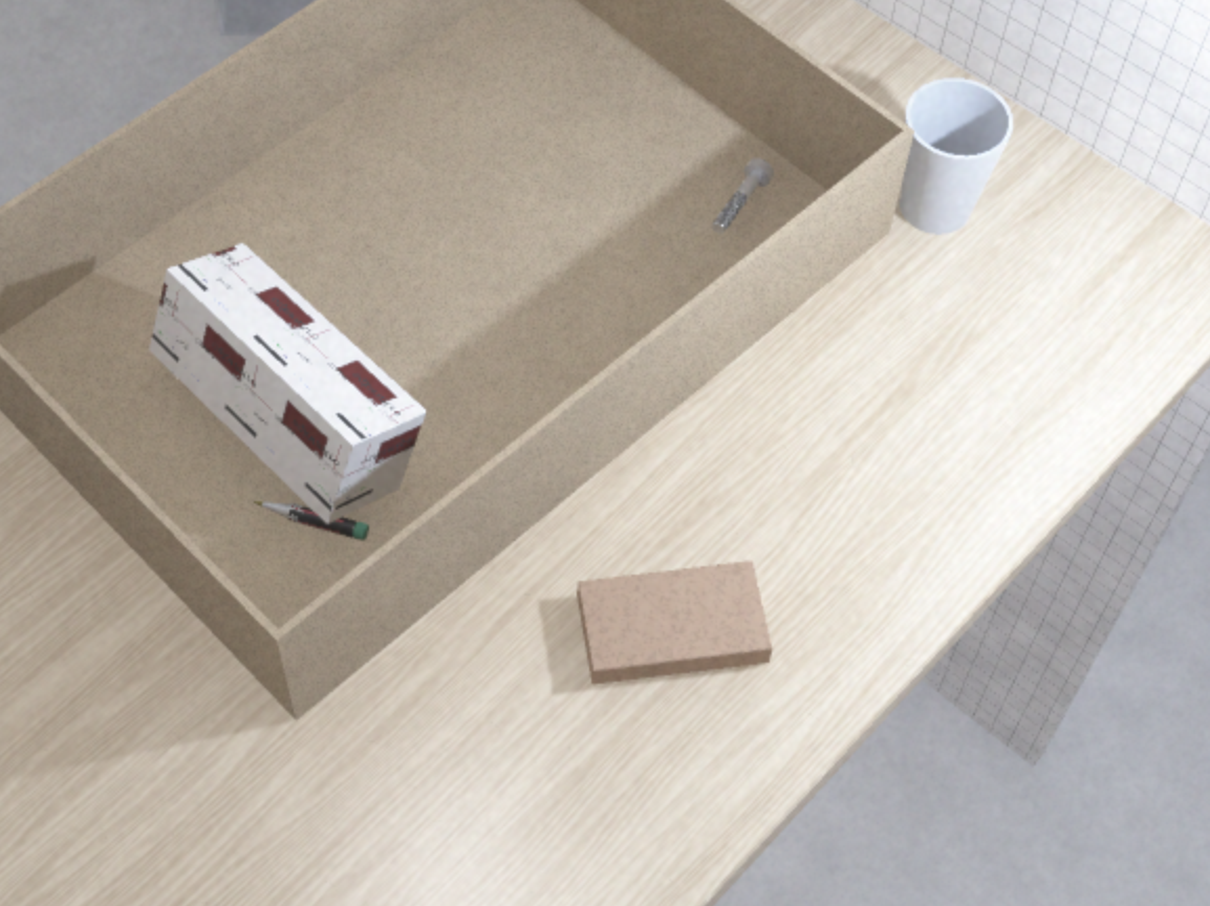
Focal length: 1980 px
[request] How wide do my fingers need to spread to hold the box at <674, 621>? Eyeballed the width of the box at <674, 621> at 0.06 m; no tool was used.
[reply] about 0.07 m
